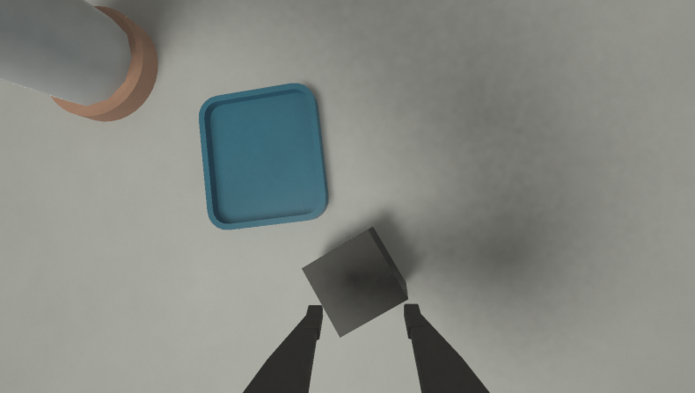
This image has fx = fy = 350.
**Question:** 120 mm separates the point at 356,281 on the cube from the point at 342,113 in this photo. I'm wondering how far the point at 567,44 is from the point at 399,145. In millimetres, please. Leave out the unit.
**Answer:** 130

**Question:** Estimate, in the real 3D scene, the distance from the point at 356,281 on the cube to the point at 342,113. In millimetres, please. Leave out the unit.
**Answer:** 120

